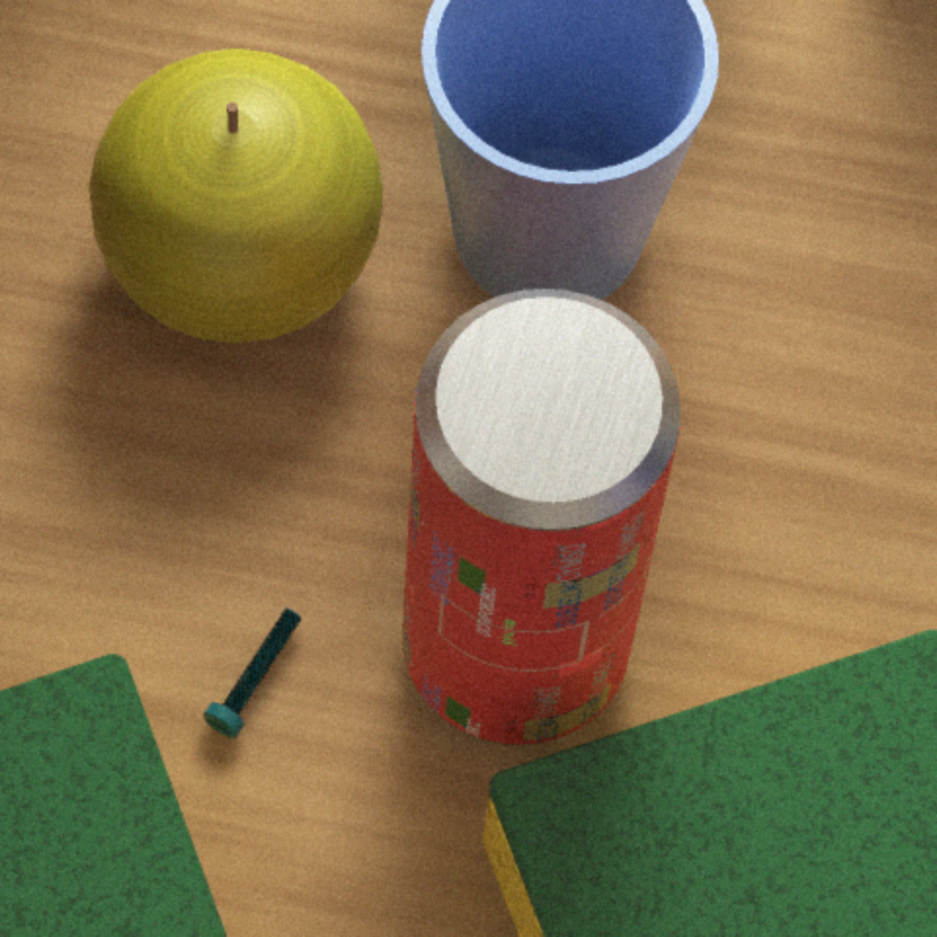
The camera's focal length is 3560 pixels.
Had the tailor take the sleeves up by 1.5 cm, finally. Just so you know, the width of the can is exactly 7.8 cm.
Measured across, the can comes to 7.8 cm.
